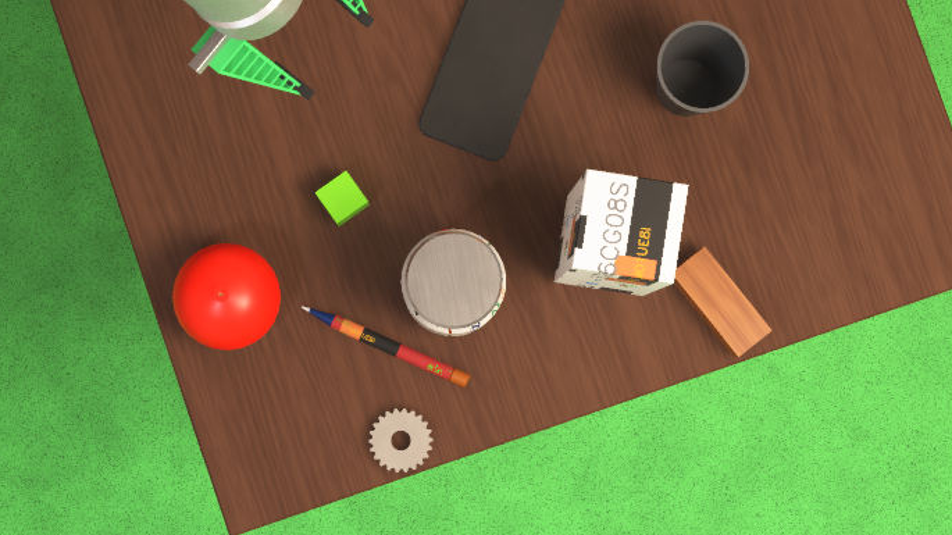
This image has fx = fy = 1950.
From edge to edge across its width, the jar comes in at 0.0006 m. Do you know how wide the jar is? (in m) I think there's been a mix-up: it looks like 0.08 m, not 0.0006 m.
